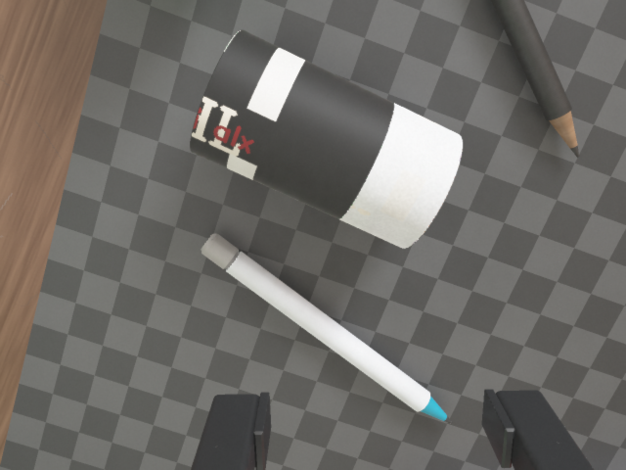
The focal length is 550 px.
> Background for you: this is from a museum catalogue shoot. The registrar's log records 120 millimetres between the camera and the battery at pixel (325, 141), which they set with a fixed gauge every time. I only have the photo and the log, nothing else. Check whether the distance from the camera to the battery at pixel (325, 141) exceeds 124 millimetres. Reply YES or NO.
NO.
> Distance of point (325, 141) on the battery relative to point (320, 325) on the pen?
I get 61 millimetres.
